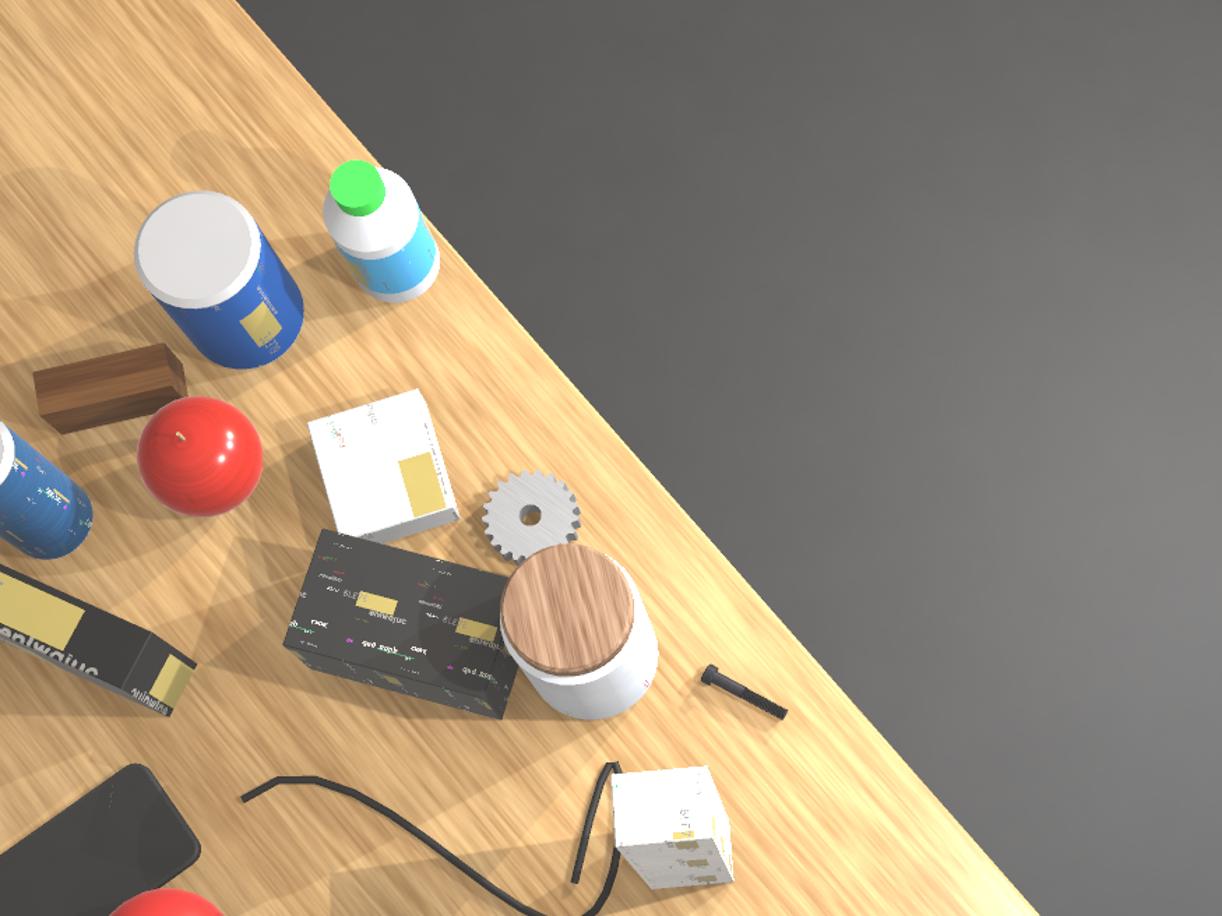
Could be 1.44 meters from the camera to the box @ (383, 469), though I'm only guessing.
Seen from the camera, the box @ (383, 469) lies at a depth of 1.28 meters.
